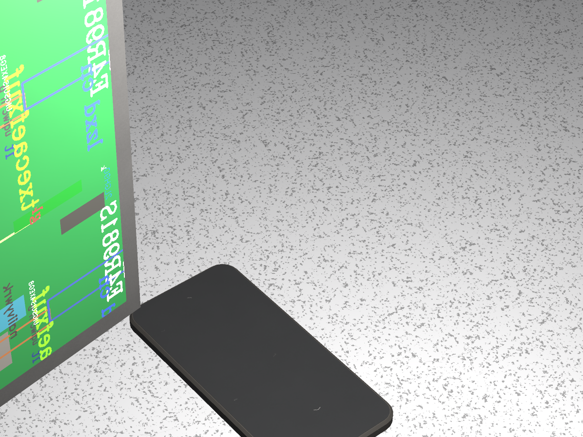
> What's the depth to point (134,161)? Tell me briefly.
98.4 cm.
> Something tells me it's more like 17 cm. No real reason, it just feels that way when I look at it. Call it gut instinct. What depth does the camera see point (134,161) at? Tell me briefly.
98.4 cm from the camera.
